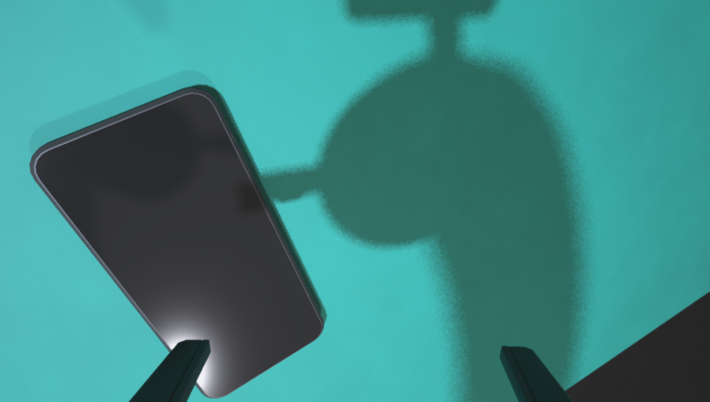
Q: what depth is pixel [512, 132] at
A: about 24.5 cm
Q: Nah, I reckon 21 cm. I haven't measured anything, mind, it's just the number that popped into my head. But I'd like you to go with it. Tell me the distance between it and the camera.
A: about 24.5 cm
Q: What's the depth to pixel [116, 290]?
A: about 17.4 cm
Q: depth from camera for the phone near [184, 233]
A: about 17.1 cm
